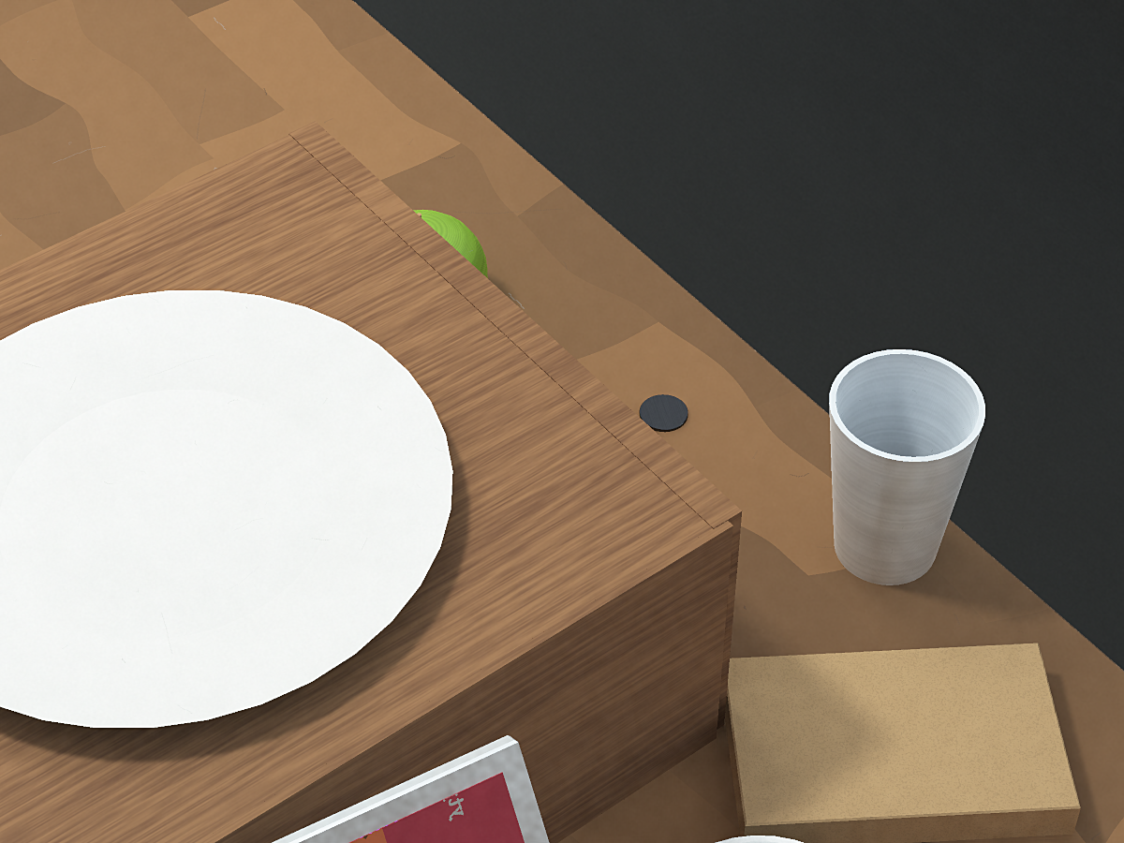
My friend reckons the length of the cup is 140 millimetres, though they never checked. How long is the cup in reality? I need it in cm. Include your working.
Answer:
Depth ≈ 109.2 cm
Edges: (907, 349), (907, 582)
Span in the image = 582 - 349 = 233 px
Focal length ≈ 2290 px
True span = depth · span in the image / focal length = 109.2 · 233 / 2290 = 11.1 cm
